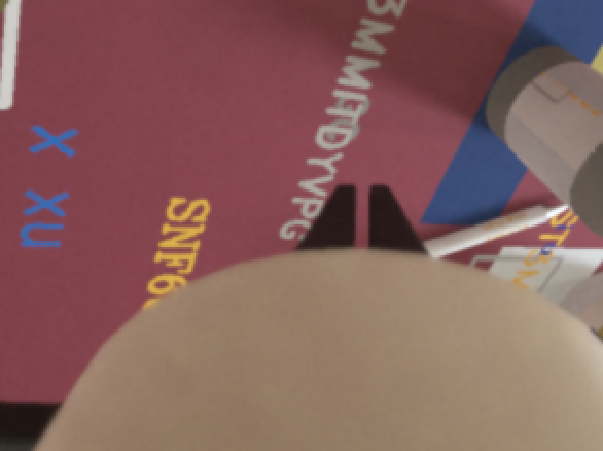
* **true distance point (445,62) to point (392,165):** 2 in
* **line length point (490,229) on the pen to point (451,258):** 1.1 in
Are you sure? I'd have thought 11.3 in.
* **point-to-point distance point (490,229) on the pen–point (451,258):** 1.1 in
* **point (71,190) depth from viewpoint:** 7.8 in
